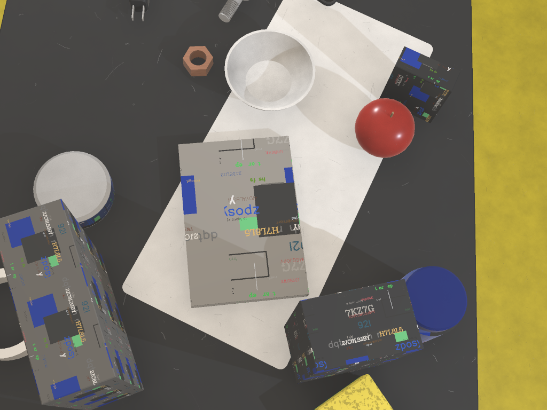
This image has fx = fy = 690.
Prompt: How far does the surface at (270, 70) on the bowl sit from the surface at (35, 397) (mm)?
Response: 465

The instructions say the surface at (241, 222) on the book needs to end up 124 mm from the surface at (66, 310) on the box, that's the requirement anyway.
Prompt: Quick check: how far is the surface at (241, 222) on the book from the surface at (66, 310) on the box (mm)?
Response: 275

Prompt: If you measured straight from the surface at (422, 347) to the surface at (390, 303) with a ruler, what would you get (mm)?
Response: 47

